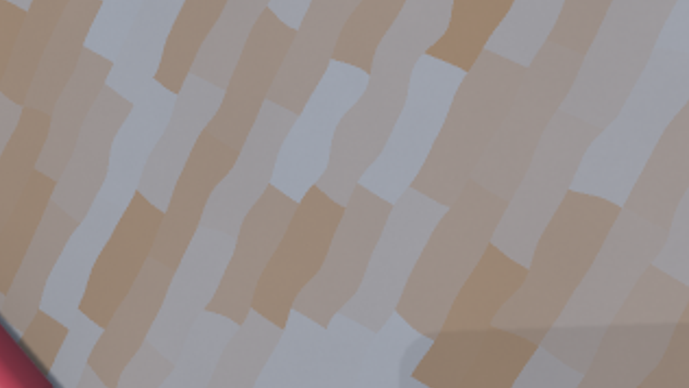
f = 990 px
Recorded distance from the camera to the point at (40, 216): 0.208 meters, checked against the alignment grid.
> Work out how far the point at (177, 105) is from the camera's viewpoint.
Roughly 0.198 meters
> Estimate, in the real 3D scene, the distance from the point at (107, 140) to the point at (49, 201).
Roughly 0.019 meters
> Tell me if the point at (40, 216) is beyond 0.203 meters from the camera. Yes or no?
Yes
